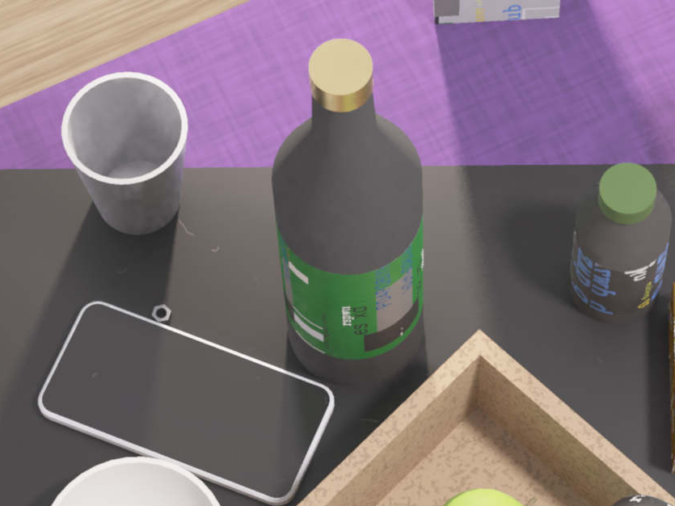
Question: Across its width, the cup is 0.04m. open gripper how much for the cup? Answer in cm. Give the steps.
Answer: Physical span = 4.0 cm (from the question)
Answer: 4.0 cm
